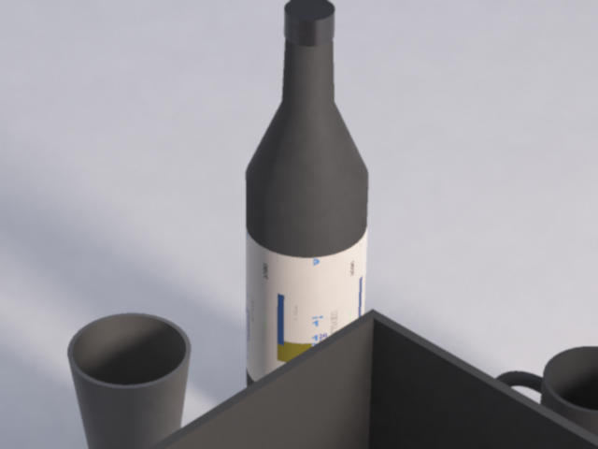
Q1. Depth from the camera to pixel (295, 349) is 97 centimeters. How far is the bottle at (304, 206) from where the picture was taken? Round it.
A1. 93 centimeters

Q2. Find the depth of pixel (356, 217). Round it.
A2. 94 centimeters

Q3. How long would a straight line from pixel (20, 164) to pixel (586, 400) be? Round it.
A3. 40 centimeters

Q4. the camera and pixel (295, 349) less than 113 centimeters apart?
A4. Yes

